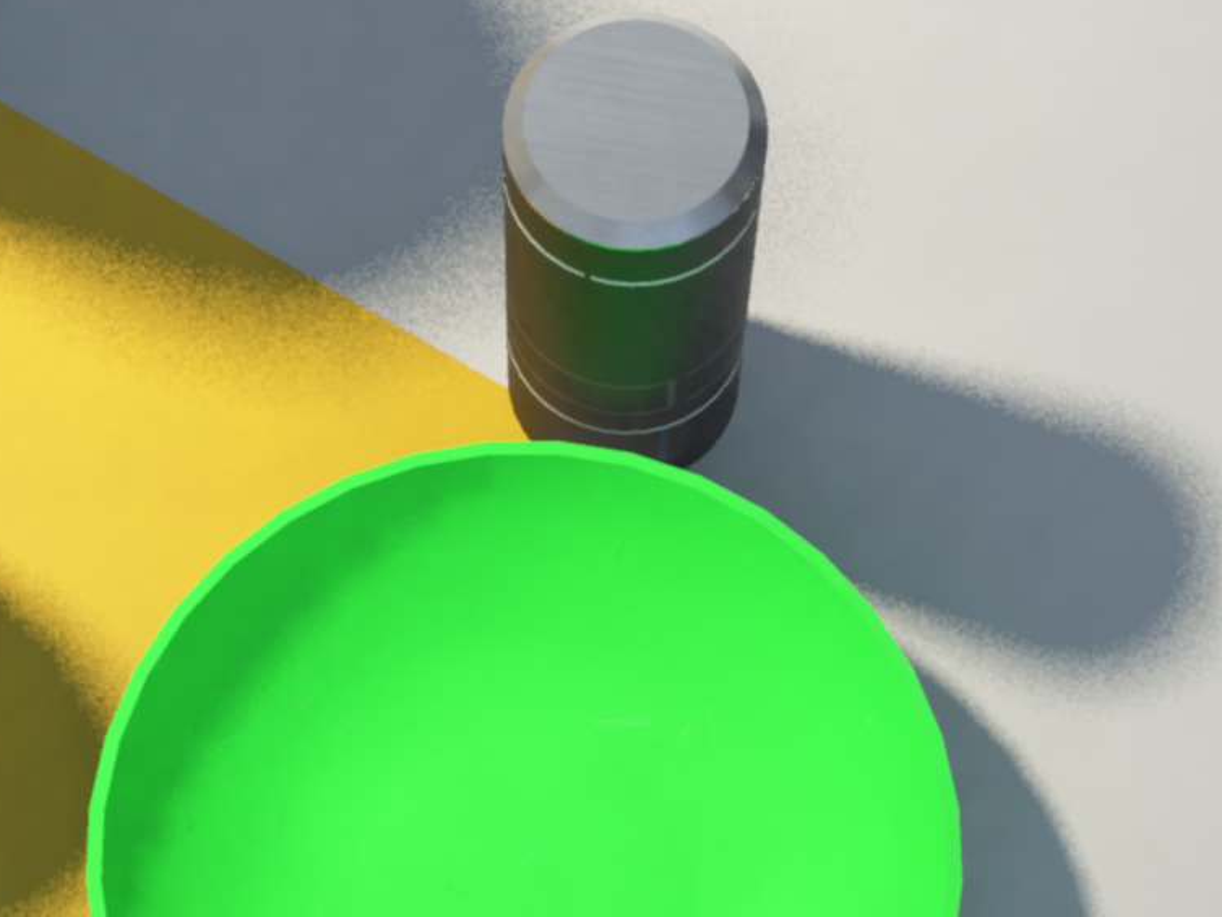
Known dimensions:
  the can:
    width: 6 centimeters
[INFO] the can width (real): 6 centimeters
